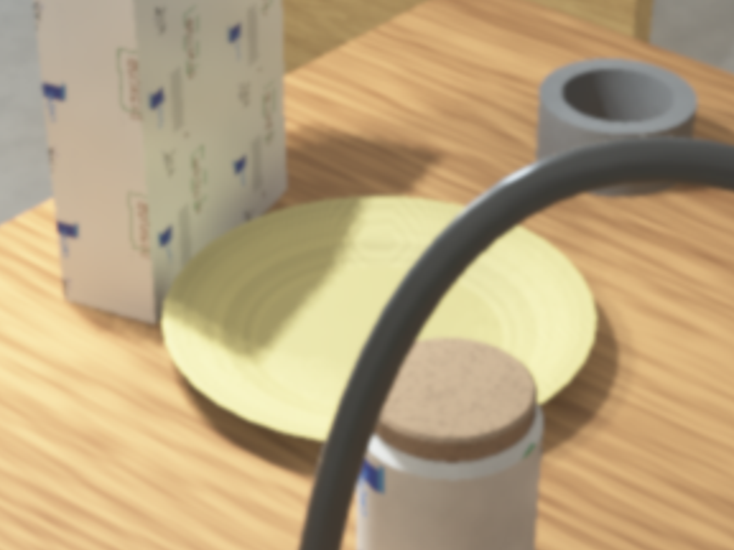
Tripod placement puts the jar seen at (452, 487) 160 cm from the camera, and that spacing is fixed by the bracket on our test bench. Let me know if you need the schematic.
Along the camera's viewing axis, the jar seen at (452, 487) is 160 cm out.
